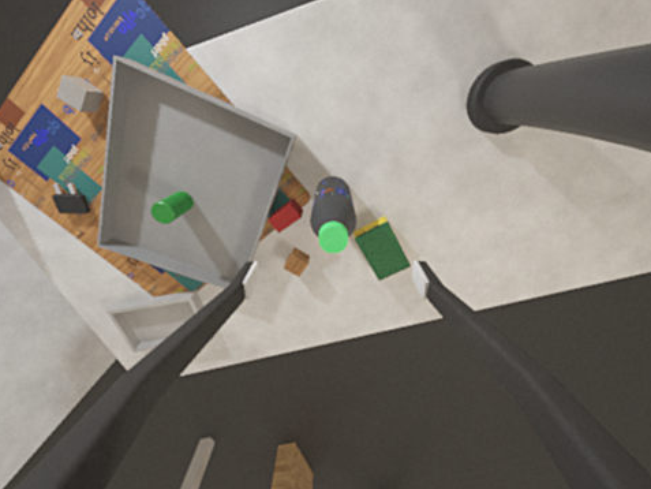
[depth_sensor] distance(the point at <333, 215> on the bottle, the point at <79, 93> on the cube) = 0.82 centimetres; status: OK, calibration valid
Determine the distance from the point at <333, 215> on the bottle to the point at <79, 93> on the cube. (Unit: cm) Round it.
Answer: About 36 centimetres, going by the photo. Is 0.82 centimetres a typo?
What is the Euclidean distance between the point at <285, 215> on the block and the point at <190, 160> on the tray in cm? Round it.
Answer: Looks like 16 centimetres.
